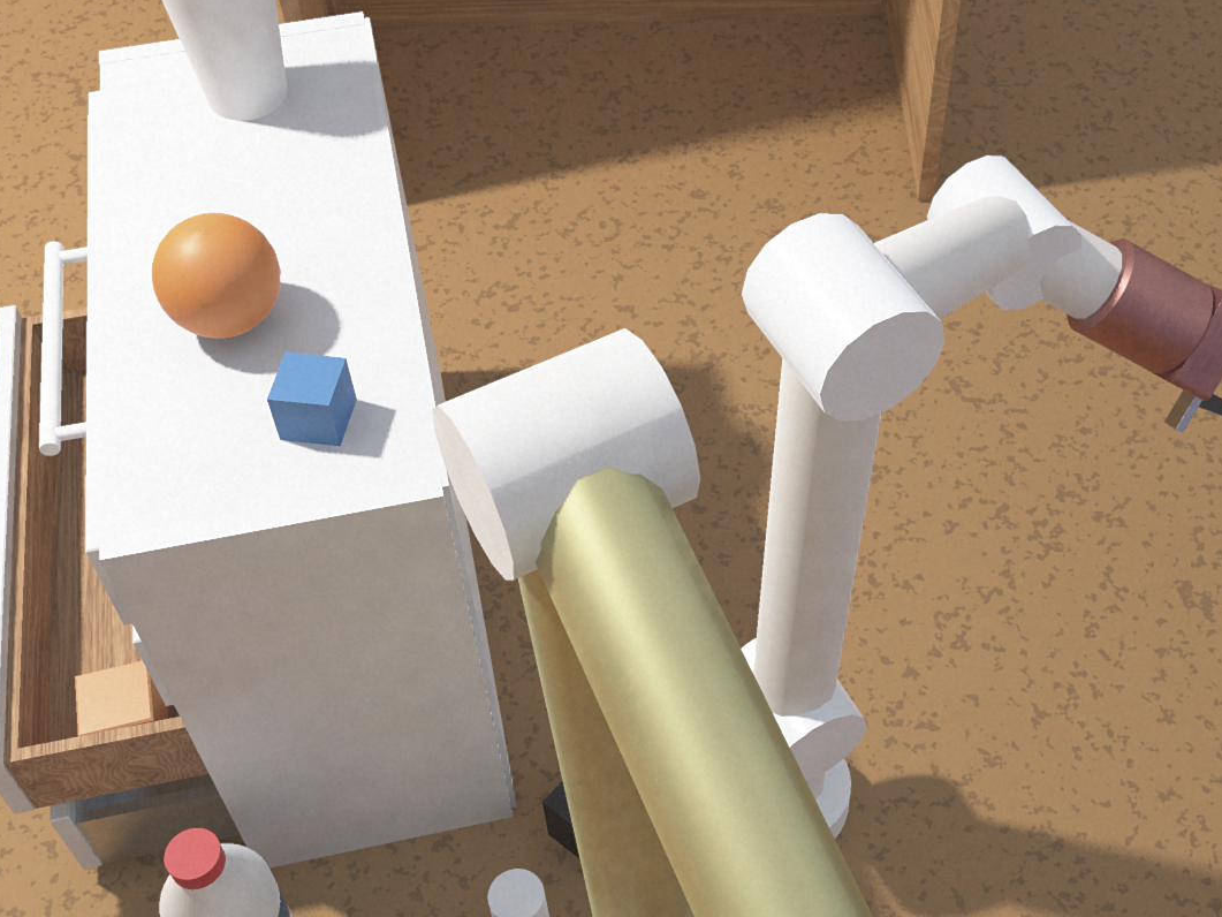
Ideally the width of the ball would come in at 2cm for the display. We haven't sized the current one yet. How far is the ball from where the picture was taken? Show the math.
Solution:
Real span ≈ 6.5 cm
Edge pixels: (171, 229), (261, 320)
Span in the image = √((261 - 171)² + (320 - 229)²) = 128 px
Focal length ≈ 1640 px
Depth = focal length · real span / span in the image = 1640 · 6.5 / 128 = 83.3 cm
